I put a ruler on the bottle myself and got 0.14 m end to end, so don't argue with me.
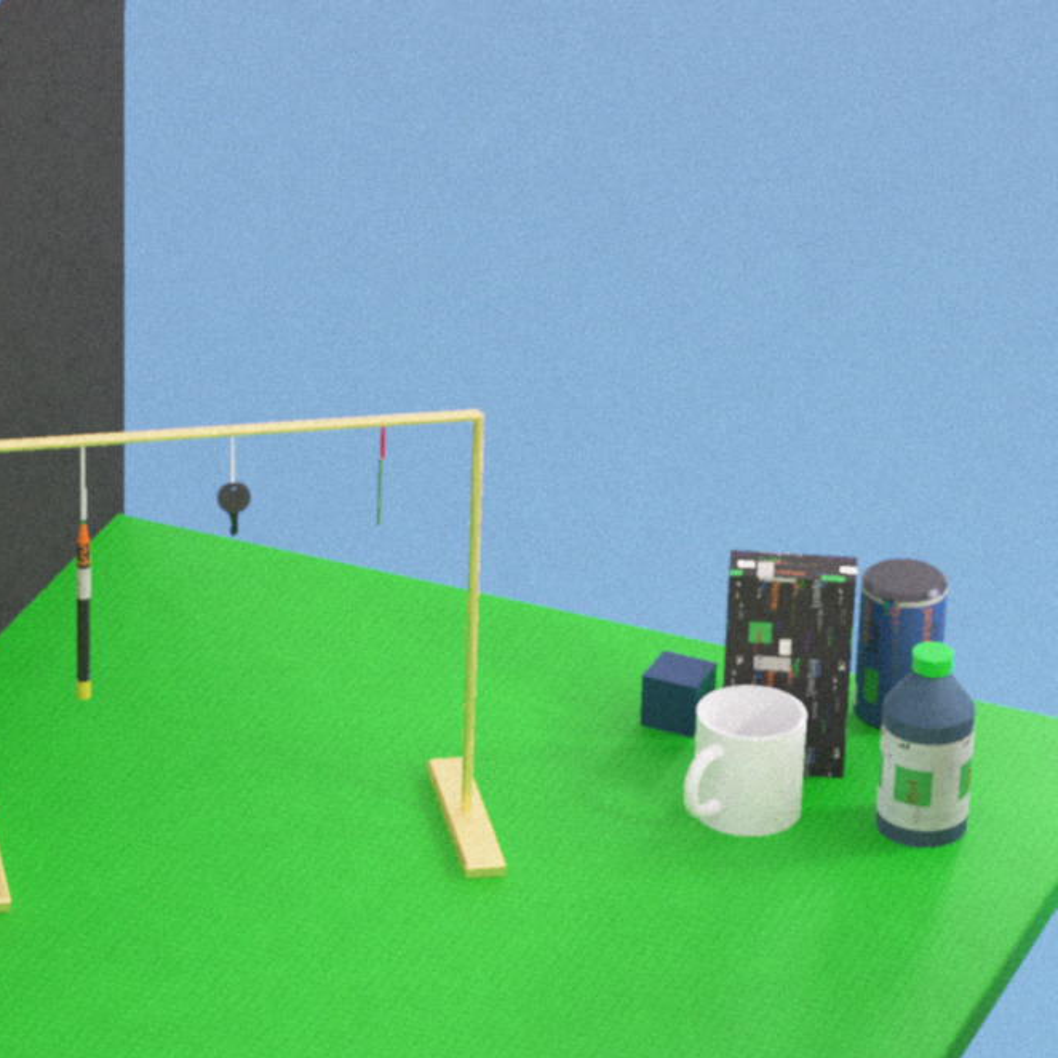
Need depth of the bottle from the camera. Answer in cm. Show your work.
True span ≈ 14.0 cm (as stated)
Opposite edges: (919, 847), (934, 643)
Apparent span = √((934 − 919)² + (847 − 643)²) = 205 px
Focal length ≈ 6460 px
Depth = focal length × true span ÷ apparent span = 6460 × 14.0 ÷ 205 = 441.2 cm
